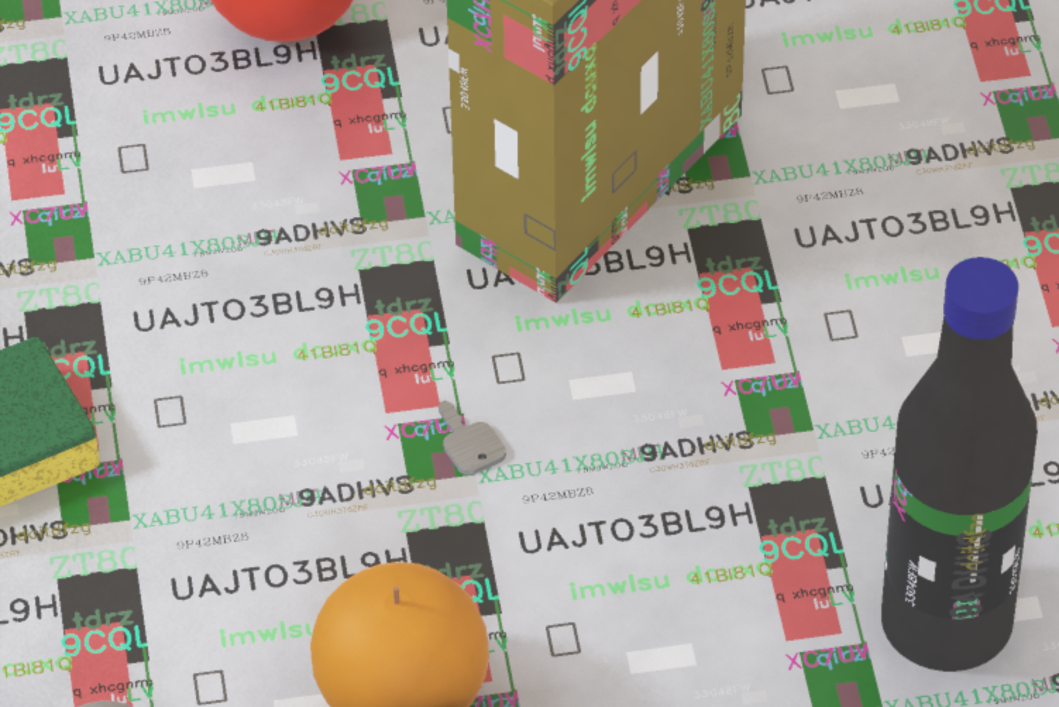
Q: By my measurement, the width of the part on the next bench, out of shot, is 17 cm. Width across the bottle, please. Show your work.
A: Distance ≈ 194.9 cm
Edge pixels: (895, 457), (1032, 471)
Span in pixels = √((1032 - 895)² + (471 - 457)²) = 138 px
Focal length ≈ 4580 px
Real span = distance · span in pixels / focal length = 194.9 · 138 / 4580 = 5.9 cm
